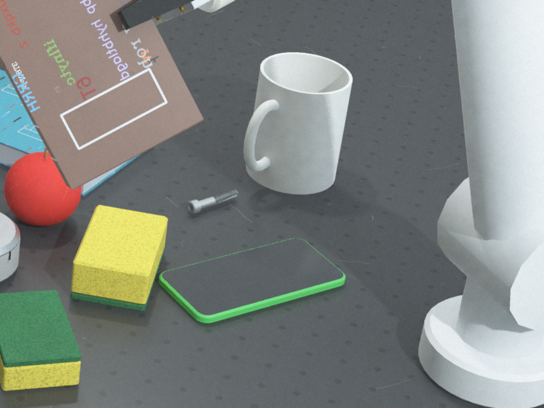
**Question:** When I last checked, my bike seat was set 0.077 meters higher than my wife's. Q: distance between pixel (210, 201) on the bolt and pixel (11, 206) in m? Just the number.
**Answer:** 0.19

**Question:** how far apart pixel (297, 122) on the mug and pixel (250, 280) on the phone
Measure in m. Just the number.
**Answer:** 0.19

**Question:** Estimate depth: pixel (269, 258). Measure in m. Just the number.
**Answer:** 1.42

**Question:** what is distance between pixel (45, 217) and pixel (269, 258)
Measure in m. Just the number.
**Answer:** 0.2

